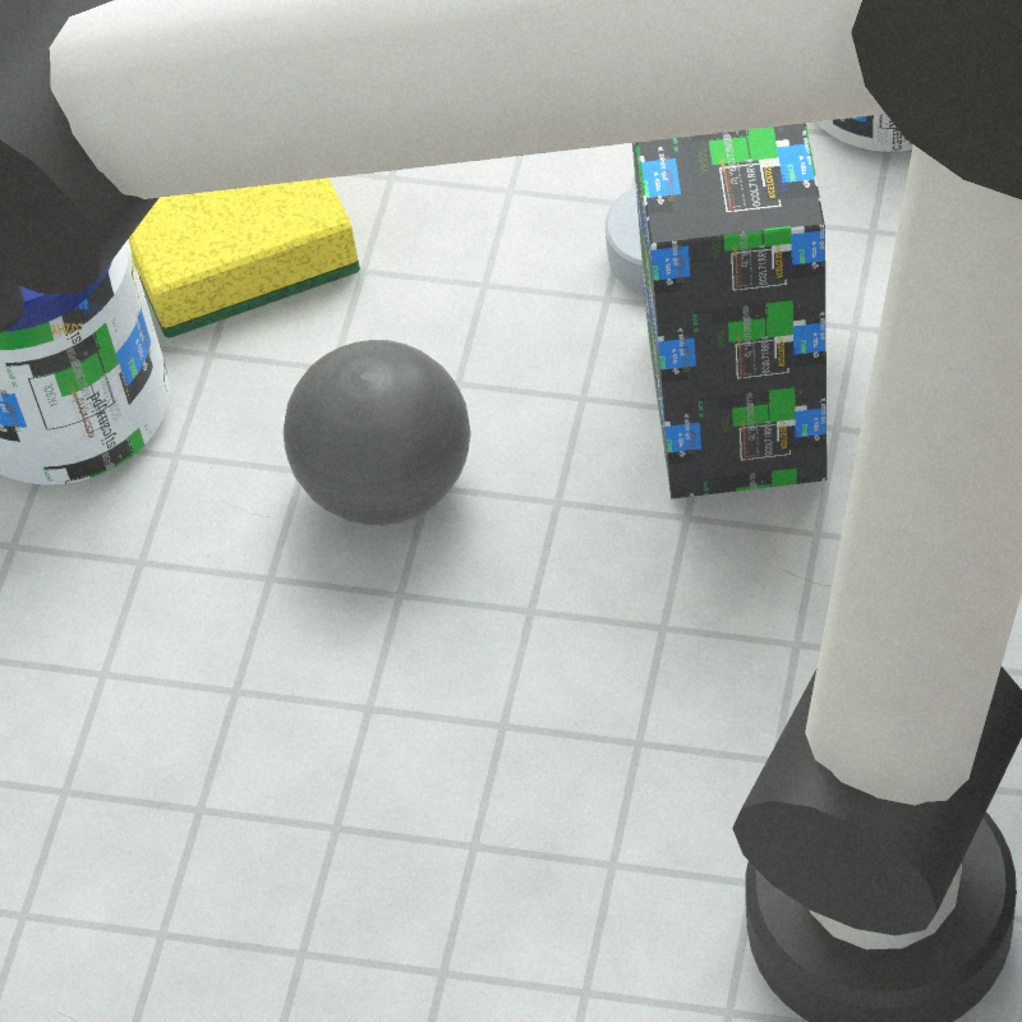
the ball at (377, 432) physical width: 7.1 centimetres
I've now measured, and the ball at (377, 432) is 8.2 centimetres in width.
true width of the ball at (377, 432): 8.2 centimetres
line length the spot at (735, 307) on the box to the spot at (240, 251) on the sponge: 28.6 centimetres
